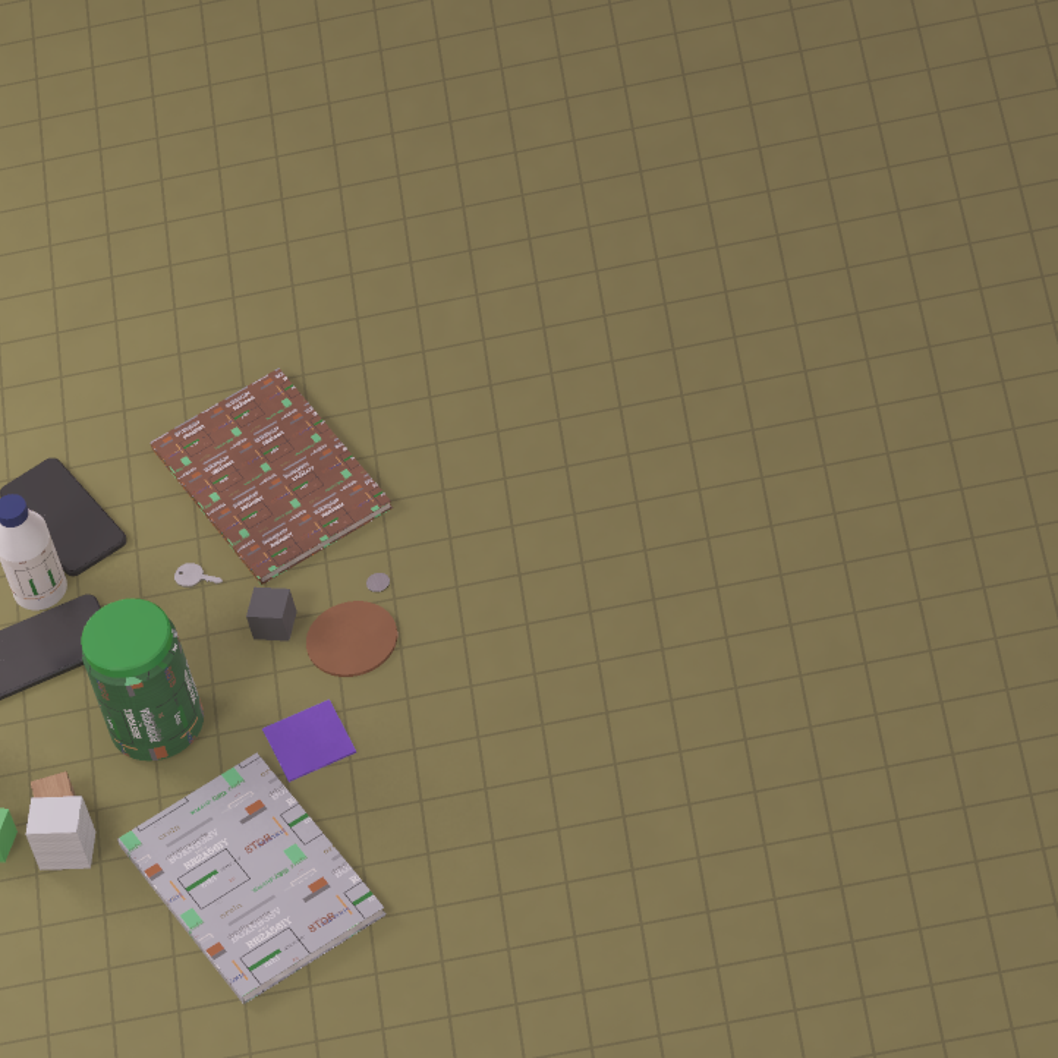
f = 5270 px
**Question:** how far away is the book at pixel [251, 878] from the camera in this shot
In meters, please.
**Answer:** 4.75

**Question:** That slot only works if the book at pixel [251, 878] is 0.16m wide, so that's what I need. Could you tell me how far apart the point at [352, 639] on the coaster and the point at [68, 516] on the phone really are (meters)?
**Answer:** 0.33

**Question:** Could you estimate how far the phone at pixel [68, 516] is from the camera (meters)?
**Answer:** 5.07

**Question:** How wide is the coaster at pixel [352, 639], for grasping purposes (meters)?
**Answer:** 0.08

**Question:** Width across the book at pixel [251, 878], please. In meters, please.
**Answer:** 0.15

